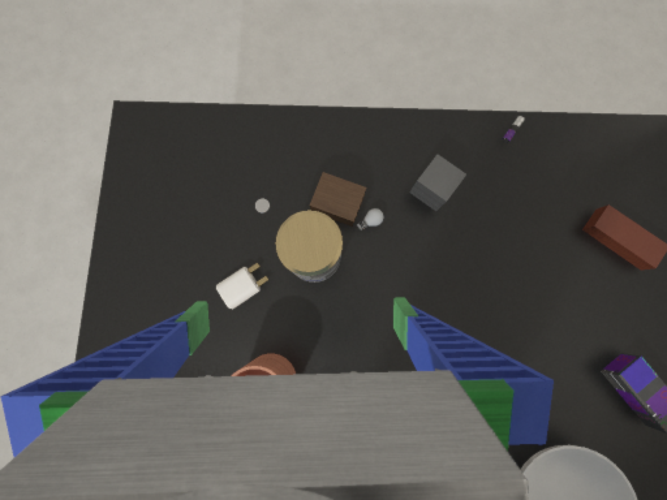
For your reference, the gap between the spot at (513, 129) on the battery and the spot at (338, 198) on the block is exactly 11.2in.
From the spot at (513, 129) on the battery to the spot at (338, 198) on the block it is 11.2in.
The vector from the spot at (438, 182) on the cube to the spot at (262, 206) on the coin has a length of 9.7in.
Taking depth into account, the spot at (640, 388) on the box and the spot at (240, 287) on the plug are 20.6in apart.
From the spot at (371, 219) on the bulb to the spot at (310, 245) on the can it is 5.1in.
